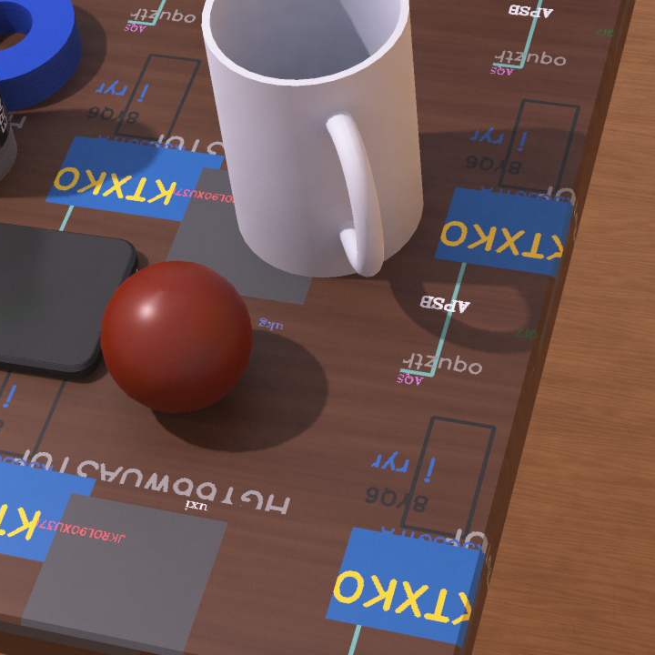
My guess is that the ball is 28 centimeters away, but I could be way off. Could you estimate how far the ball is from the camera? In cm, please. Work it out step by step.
Actual size ≈ 5.5 cm
Edges: (101, 337), (252, 337)
Apparent size = 252 − 101 = 151 px
Focal length ≈ 1980 px
Depth = focal length × actual size ÷ apparent size = 1980 × 5.5 ÷ 151 = 72.1 cm
